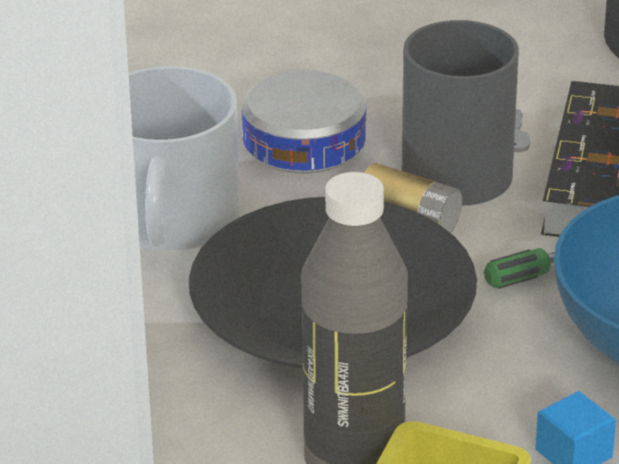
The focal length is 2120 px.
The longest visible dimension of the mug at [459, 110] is 11.3 cm.
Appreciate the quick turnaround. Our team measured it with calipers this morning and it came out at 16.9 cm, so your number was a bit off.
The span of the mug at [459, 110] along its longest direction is 16.9 cm.
